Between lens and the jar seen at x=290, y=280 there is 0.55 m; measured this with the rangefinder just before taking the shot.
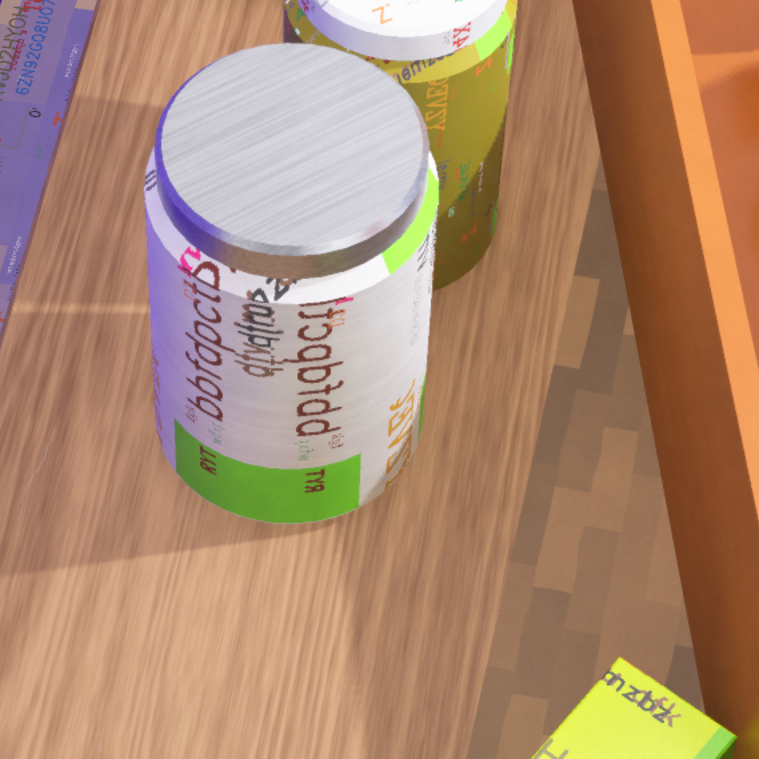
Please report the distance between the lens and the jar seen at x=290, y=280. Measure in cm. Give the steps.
Distance ≈ 55.0 cm, as given
So the depth is 55.0 cm.
